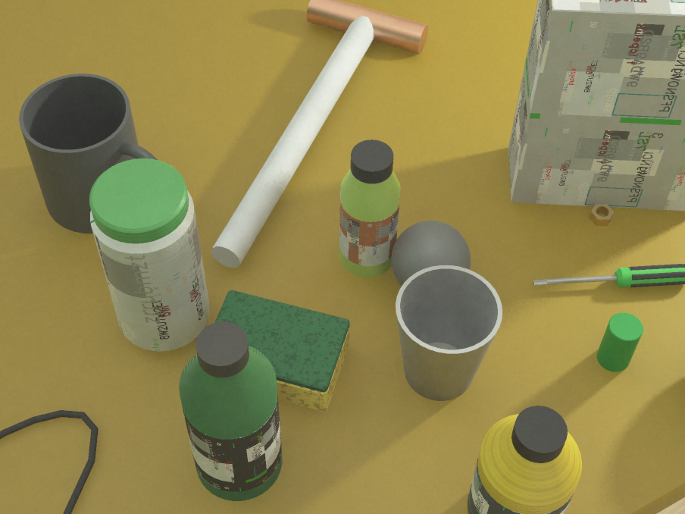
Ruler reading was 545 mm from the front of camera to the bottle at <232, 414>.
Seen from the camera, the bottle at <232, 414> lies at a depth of 545 mm.
